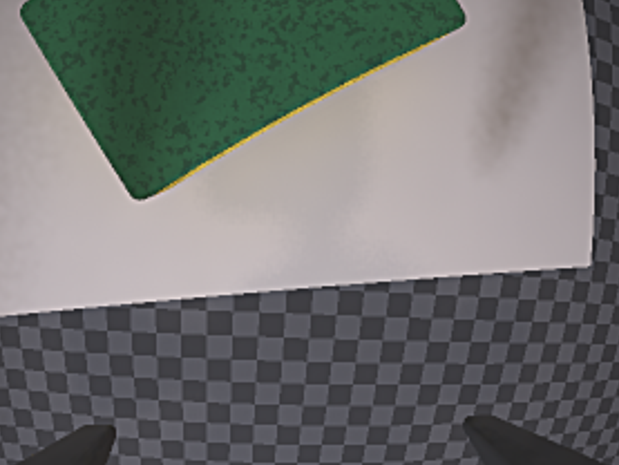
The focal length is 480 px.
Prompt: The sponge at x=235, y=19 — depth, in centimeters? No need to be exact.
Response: 10 centimetres.

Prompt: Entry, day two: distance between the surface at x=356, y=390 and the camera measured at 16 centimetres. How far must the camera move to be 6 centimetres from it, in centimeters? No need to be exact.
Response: 10 centimetres.

